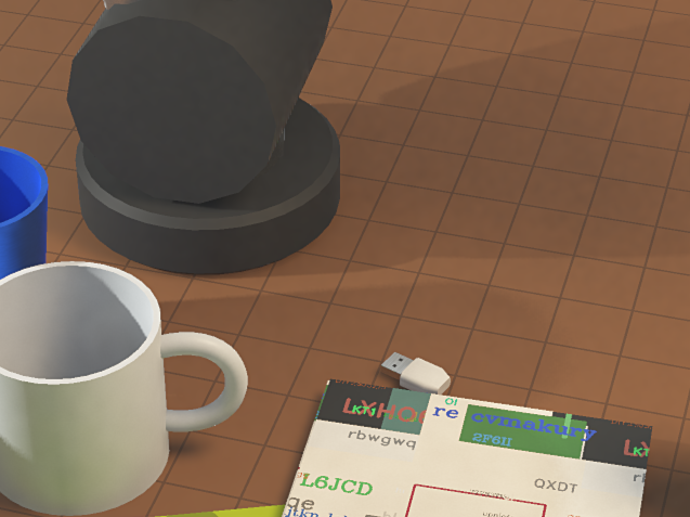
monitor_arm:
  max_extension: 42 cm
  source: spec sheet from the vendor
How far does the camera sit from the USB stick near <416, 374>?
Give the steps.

True size: about 3.3 cm
Edge pixels: (385, 362), (447, 387)
Apparent size = sqrt((447 - 385)^2 + (387 - 362)^2) = 67 px
Focal length: about 1980 px
Depth = focal length * true size / apparent size = 1980 * 3.3 / 67 = 97.5 cm
